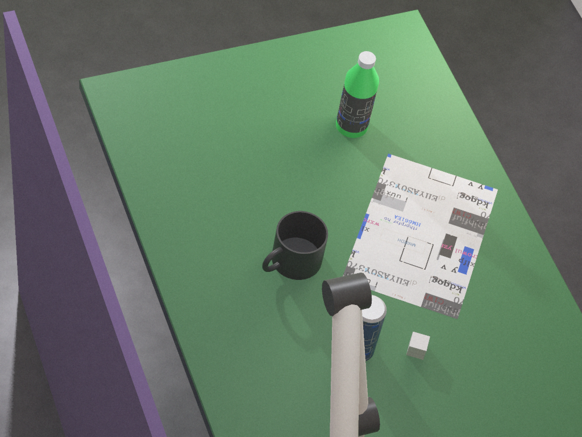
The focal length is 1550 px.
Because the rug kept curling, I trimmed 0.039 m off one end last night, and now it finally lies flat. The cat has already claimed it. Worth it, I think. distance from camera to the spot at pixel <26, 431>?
~3.19 m
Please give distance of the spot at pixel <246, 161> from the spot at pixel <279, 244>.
~0.24 m
